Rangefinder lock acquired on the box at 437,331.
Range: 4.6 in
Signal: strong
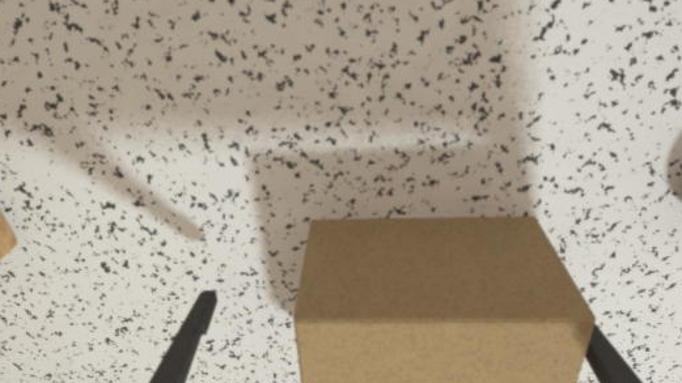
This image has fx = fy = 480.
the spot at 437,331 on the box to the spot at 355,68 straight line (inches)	2.9
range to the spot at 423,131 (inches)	5.7
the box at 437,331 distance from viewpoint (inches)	4.6
